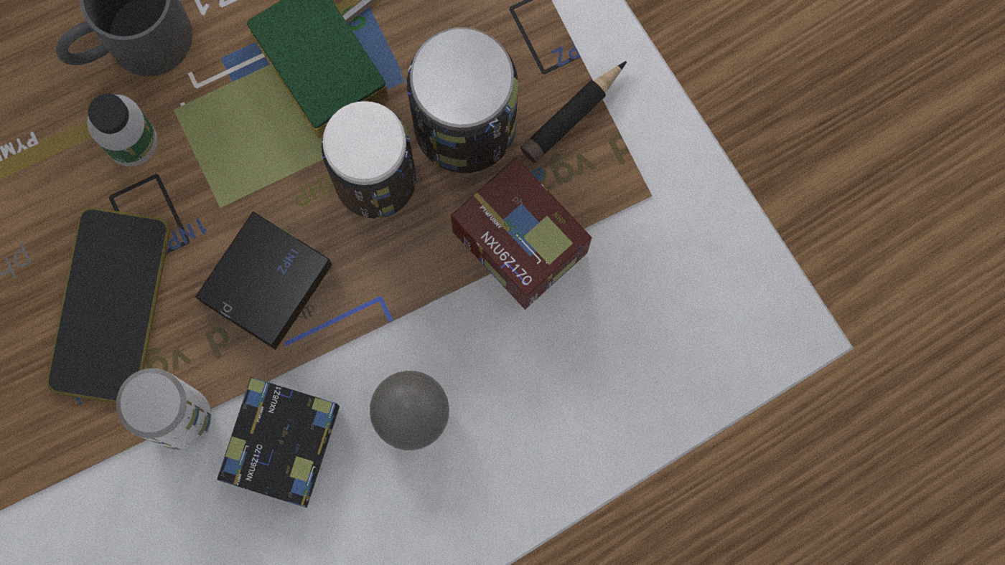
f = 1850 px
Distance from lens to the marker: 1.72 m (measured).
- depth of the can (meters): 1.55
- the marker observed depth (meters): 1.72
